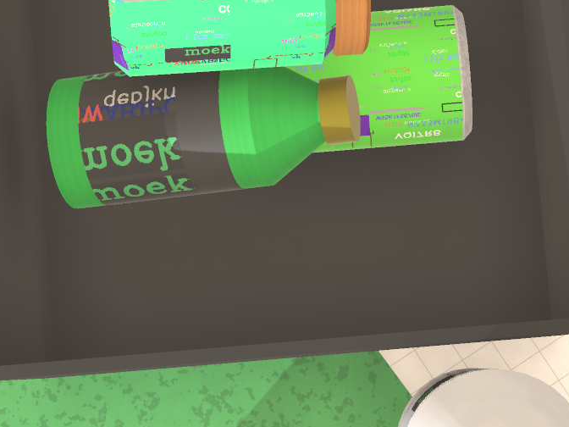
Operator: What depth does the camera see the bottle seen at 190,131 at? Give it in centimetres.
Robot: 83.9cm
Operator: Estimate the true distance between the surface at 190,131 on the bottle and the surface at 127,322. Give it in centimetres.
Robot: 15.1cm
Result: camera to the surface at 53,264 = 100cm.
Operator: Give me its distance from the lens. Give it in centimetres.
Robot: 100cm
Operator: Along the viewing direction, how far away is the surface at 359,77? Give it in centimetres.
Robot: 93.1cm
